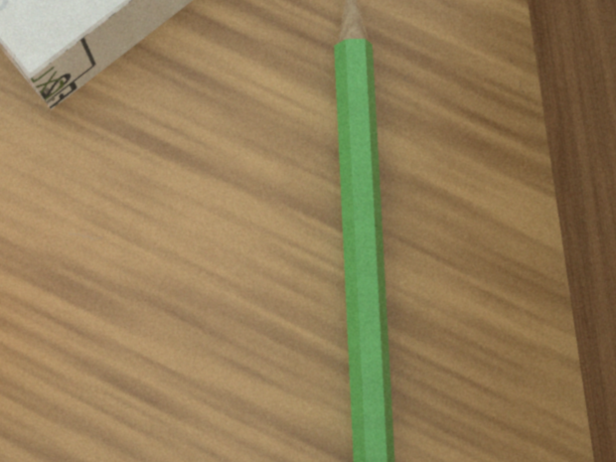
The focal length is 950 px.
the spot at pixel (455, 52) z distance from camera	27 centimeters.
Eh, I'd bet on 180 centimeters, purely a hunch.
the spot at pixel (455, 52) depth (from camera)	27 centimeters.
